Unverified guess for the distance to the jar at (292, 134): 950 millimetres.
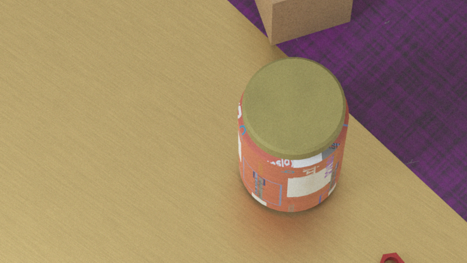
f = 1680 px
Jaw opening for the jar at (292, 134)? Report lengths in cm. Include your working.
Depth ≈ 109.3 cm
Edge pixels: (238, 134), (346, 134)
Span in the image = 346 − 238 = 108 px
Physical span = depth × span in the image / focal length = 109.3 × 108 / 1680 = 7.0 cm
